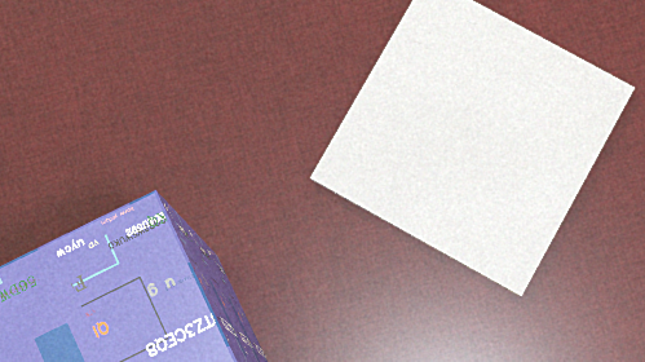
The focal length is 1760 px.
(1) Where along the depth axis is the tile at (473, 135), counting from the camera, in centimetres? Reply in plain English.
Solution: In camera coordinates, the tile at (473, 135) has a depth of 69 centimeters.
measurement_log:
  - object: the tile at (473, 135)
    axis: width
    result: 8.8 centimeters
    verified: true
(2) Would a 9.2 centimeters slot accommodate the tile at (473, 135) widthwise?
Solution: yes
